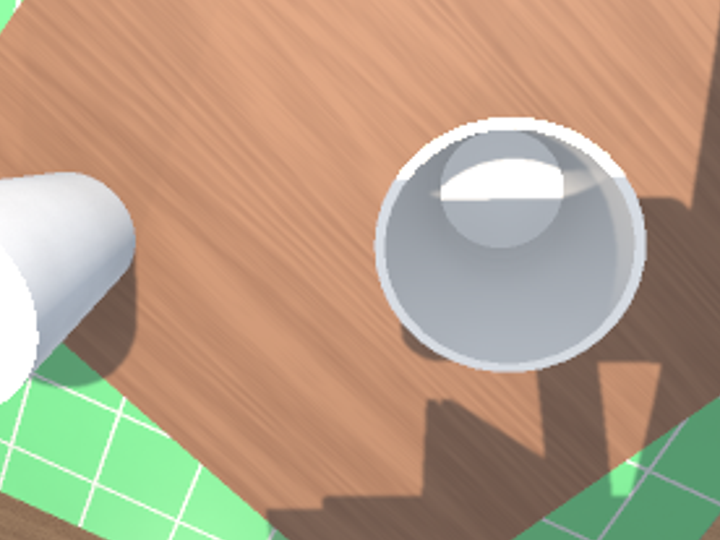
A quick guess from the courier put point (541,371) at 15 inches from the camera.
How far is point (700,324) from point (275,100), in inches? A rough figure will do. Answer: 8 inches
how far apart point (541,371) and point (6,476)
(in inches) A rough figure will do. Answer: 11 inches
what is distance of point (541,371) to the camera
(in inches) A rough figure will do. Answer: 12 inches
